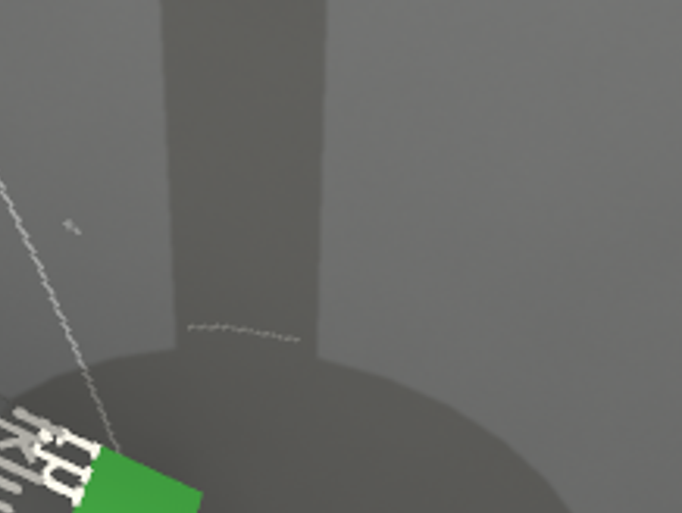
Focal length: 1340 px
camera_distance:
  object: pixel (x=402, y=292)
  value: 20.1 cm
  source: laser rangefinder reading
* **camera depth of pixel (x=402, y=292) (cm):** 20.1
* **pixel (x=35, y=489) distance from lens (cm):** 21.5
